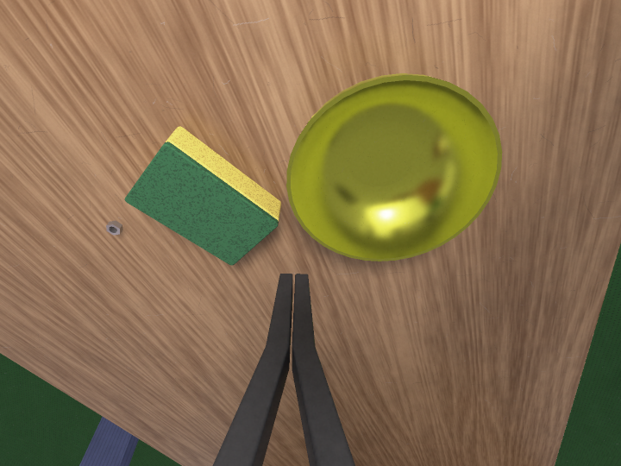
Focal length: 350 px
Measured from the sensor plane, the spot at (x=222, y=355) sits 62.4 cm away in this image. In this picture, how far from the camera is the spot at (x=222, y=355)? 62.4 cm
